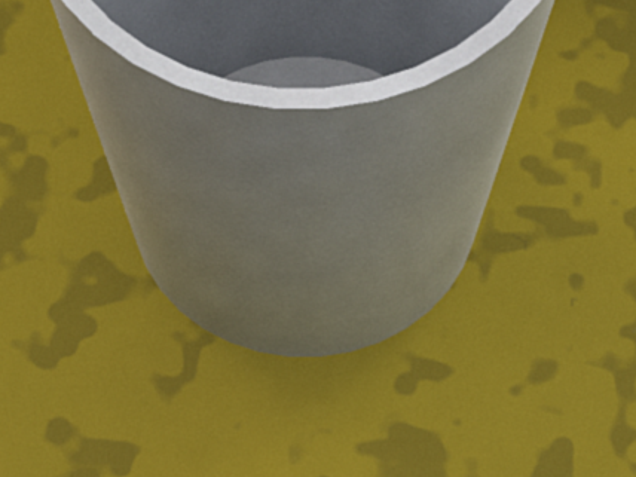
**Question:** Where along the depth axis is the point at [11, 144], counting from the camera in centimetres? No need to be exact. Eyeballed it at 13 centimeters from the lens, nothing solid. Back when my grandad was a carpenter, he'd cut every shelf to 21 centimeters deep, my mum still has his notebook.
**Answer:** 62 centimeters.

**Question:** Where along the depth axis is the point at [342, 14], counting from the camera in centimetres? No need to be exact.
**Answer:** 61 centimeters.

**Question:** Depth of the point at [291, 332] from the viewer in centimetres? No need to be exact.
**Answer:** 59 centimeters.

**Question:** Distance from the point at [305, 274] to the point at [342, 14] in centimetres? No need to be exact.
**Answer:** 6 centimeters.

